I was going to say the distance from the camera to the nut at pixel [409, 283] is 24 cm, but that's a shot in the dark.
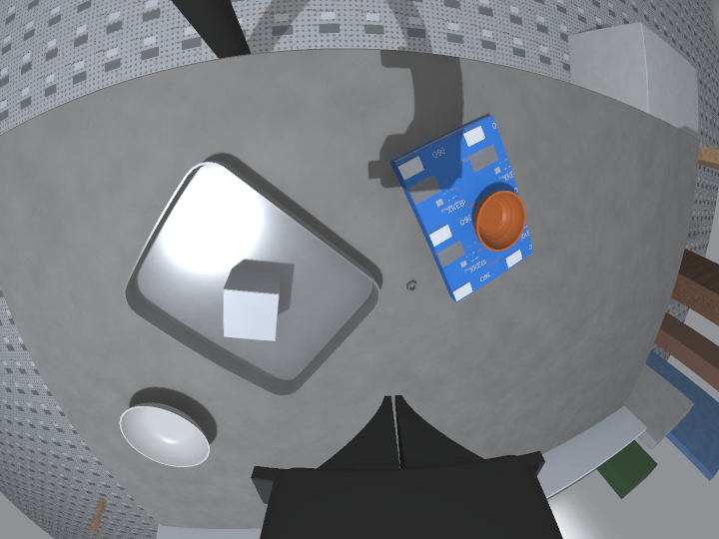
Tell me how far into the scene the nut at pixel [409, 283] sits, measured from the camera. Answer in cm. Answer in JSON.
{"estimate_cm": 43.4}
